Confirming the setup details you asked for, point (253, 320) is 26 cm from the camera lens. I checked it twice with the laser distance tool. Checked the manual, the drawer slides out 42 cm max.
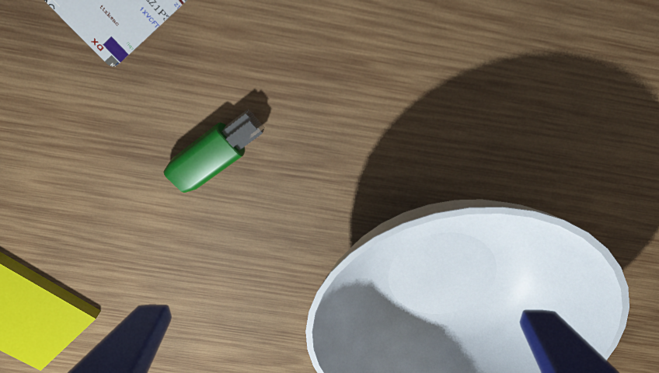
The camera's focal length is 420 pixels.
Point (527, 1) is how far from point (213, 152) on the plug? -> about 14.7 cm
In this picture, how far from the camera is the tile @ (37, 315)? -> about 25.1 cm
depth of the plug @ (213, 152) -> about 19 cm
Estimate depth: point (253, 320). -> 26 cm
